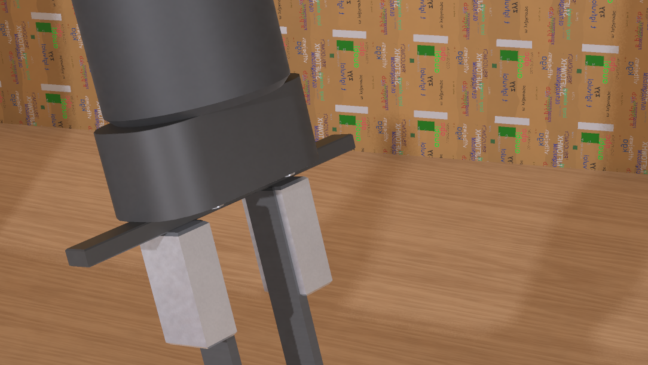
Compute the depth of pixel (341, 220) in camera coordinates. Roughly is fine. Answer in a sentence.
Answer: It's about 264 cm away.
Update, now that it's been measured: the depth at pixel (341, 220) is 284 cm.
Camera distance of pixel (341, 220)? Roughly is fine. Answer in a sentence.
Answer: I'll go with the given 284 cm.
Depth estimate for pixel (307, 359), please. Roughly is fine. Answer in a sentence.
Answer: The depth is 54 cm.
